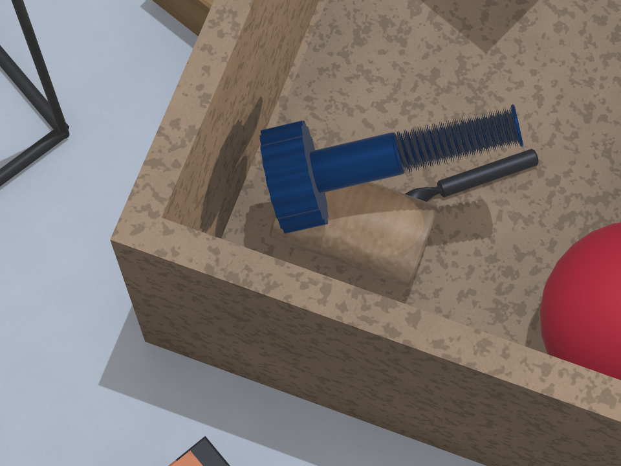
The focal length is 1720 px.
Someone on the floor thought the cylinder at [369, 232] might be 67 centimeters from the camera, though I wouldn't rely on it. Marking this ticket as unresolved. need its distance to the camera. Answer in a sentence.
The cylinder at [369, 232] sits about 63.4 centimeters away.
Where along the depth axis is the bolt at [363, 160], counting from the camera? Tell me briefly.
60.5 centimeters or so.
